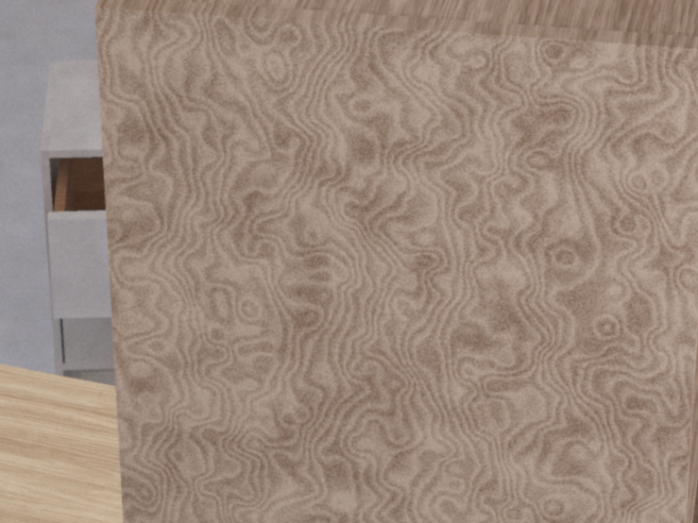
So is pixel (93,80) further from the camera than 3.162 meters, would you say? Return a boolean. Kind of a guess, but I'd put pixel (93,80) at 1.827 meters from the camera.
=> False.
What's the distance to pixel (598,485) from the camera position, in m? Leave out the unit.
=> 0.969
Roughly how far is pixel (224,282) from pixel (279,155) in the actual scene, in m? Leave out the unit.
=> 0.052
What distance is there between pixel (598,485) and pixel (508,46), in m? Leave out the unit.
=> 0.162
